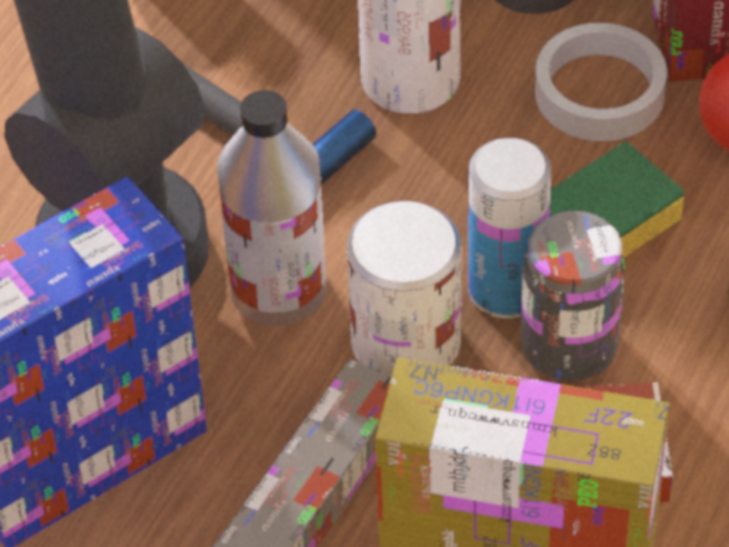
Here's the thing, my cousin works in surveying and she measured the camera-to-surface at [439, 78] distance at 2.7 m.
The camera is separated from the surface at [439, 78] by 2.7 m.
